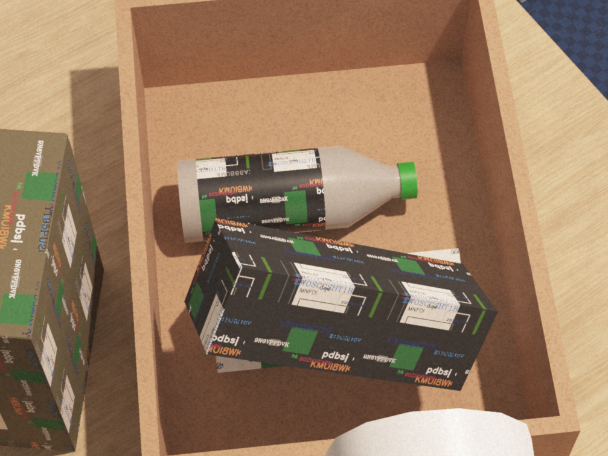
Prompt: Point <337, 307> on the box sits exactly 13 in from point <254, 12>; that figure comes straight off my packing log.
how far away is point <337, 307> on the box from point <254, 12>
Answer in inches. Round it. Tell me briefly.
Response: Straight line: 13 in.

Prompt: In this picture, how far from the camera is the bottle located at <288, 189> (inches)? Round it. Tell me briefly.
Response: Depth: 48 in.

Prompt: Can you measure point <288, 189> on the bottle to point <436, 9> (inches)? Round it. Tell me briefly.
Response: Straight line: 8 in.

